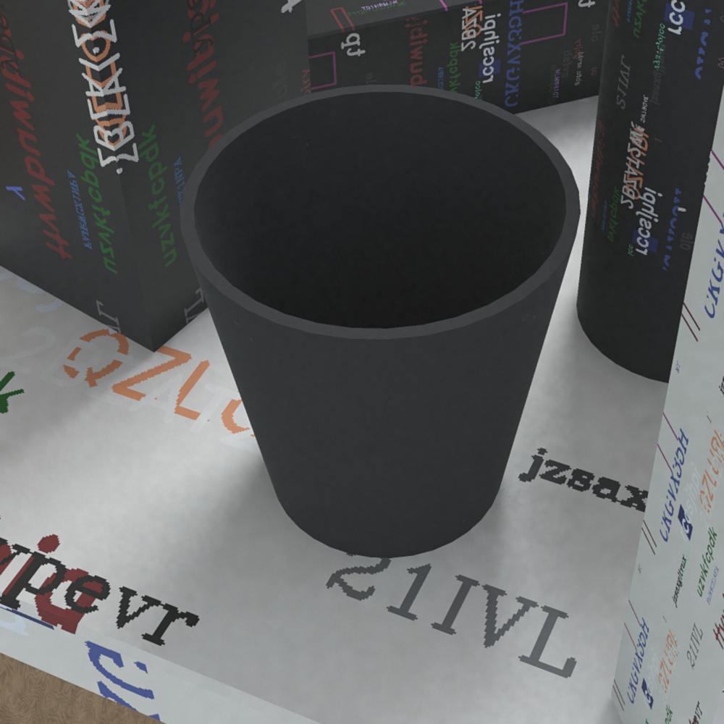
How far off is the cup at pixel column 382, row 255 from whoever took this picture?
354 millimetres.
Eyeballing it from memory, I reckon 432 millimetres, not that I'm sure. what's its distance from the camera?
354 millimetres.
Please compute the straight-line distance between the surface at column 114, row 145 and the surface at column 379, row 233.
69 millimetres.
